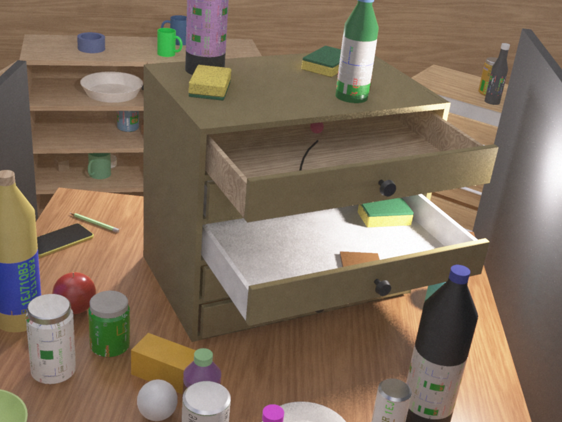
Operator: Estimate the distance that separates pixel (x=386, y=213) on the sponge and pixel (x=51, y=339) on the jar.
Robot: 67 centimeters
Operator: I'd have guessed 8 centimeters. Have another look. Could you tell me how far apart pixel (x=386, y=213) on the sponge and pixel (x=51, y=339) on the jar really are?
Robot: 67 centimeters
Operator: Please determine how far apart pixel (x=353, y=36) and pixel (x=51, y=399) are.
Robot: 81 centimeters
